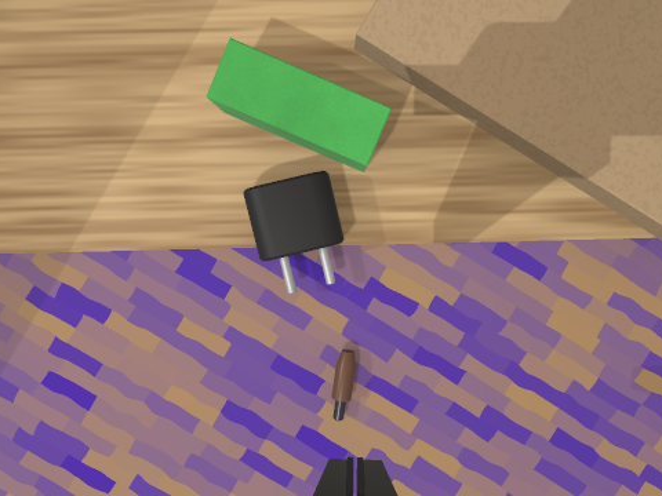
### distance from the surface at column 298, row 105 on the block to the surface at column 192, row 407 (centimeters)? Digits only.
15.9

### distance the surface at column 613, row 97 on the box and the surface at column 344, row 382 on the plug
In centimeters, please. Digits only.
18.1

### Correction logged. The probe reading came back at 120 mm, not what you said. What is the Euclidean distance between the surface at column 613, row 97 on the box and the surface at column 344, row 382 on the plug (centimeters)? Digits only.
12

